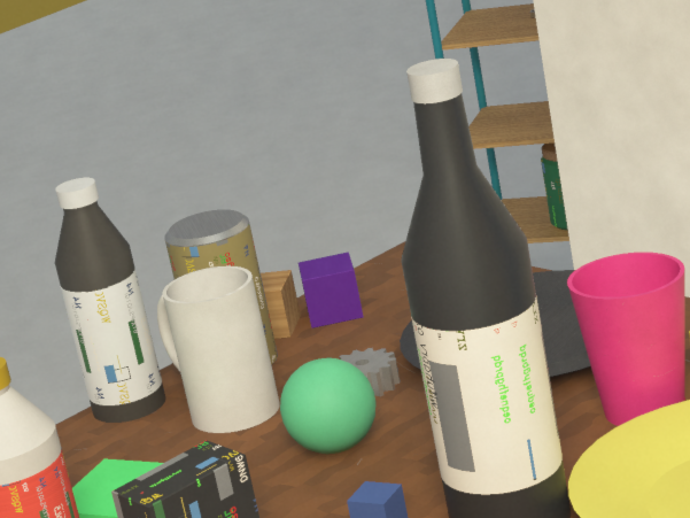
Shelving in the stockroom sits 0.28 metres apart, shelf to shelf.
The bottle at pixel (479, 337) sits 1.22 metres from the camera.
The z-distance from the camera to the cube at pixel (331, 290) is 1.64 metres.
